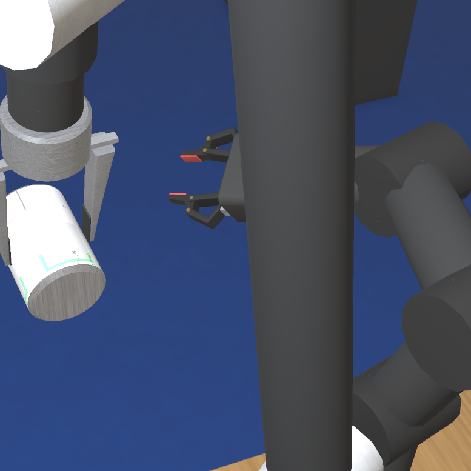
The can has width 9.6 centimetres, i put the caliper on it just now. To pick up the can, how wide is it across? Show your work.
True size = 9.6 cm (given)
So the width is 9.6 cm.
